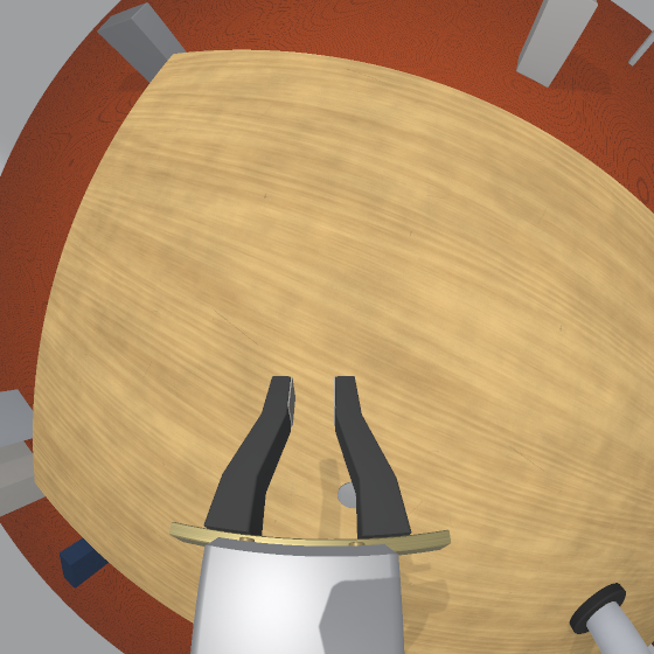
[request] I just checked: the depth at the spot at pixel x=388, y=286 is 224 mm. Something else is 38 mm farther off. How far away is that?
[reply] 262 mm
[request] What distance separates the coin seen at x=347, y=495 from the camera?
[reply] Around 225 mm
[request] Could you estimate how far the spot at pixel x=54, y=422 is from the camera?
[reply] Around 288 mm
